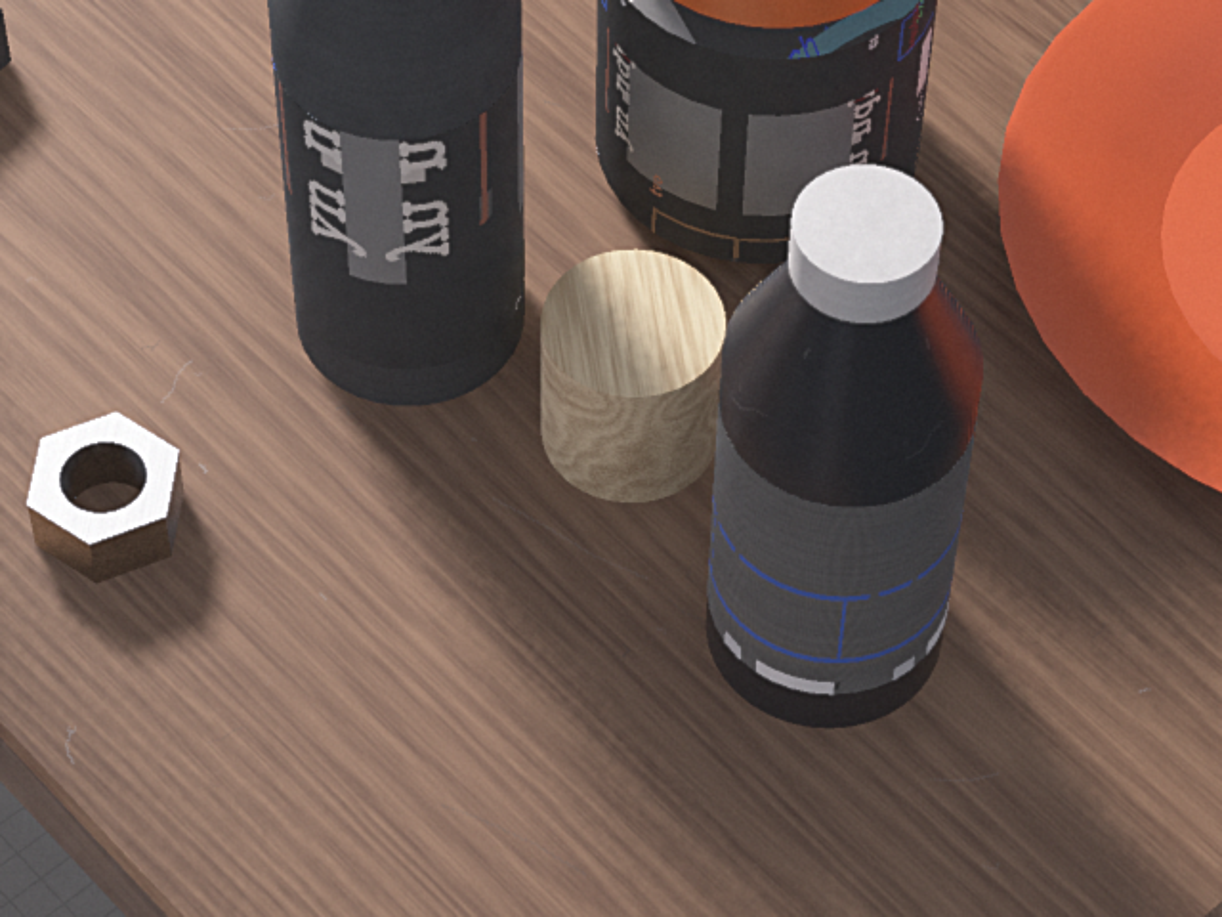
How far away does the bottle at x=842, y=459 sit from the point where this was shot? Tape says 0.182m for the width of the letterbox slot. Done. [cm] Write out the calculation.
Physical size ≈ 5.3 cm
Endpoints: (717, 437), (971, 455)
Size in pixels = √((971 − 717)² + (455 − 437)²) = 255 px
Focal length ≈ 3850 px
Depth = focal length × physical size / size in pixels = 3850 × 5.3 / 255 = 80.0 cm
